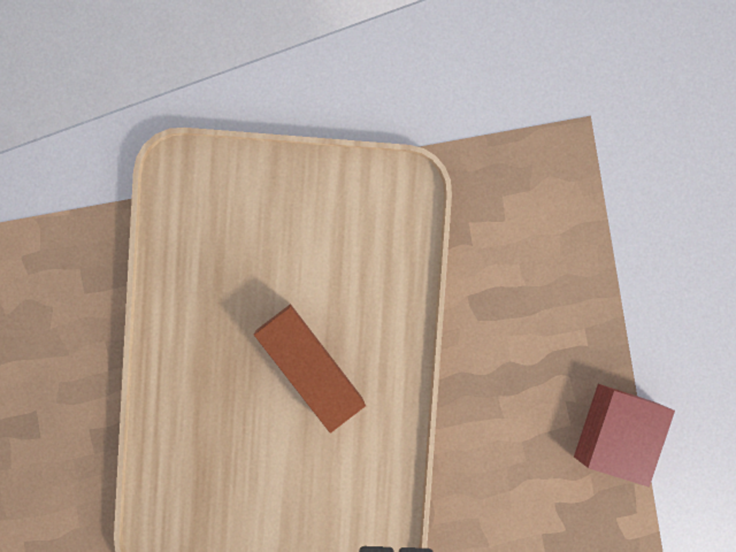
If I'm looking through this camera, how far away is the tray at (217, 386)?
The camera is 386 mm from the tray at (217, 386).
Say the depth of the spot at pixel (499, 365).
Somewhere near 407 mm.
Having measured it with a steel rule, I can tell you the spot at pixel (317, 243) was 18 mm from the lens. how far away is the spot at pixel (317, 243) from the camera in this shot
I think there's been a mix-up: it looks like 389 mm, not 18 mm.
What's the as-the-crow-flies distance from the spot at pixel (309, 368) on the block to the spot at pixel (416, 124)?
Just about 162 mm.
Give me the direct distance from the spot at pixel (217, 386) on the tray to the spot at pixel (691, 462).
approx 308 mm
